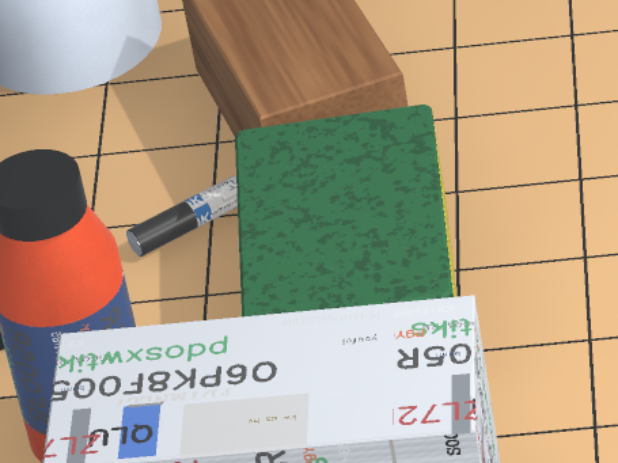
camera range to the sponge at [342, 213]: 47.6 inches
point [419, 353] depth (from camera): 43.1 inches
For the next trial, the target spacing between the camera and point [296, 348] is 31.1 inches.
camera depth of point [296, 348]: 43.6 inches
